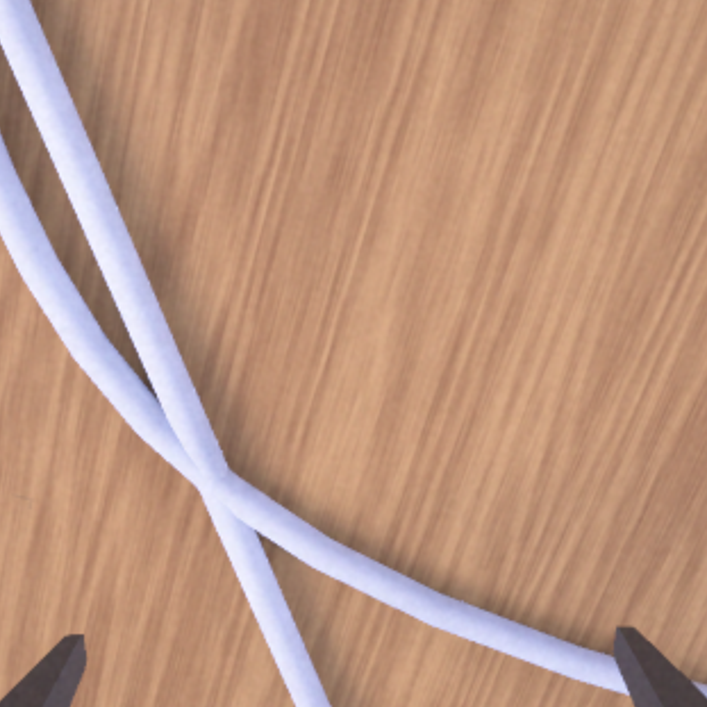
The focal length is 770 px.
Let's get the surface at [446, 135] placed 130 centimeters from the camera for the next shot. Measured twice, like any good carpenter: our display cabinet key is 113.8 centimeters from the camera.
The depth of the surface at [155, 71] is 12.7 centimeters.
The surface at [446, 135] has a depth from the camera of 13.2 centimeters.
